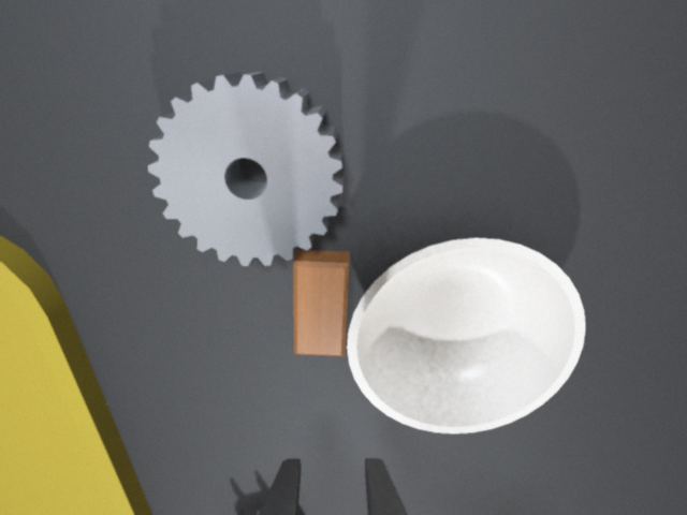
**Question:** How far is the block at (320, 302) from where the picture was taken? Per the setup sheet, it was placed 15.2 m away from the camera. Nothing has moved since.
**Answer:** Roughly 15.2cm. The 15.2 m figure must have the wrong number or unit.

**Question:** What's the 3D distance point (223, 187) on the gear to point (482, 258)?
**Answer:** 8.6cm

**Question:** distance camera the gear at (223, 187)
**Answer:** 12.9cm

